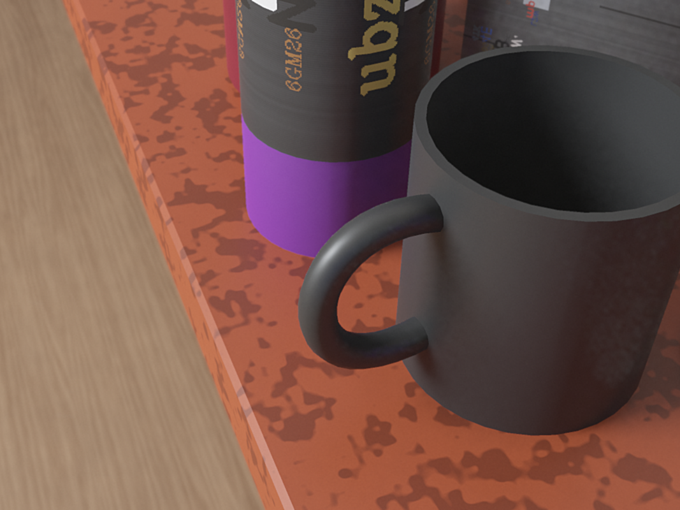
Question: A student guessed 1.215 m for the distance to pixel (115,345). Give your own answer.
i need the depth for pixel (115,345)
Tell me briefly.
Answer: Somewhere near 1.235 m.

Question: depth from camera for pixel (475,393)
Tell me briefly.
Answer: Looks like 0.27 m.

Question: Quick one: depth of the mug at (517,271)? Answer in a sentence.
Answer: It's about 0.236 m away.

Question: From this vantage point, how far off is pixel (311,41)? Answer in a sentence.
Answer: That's 0.271 m.

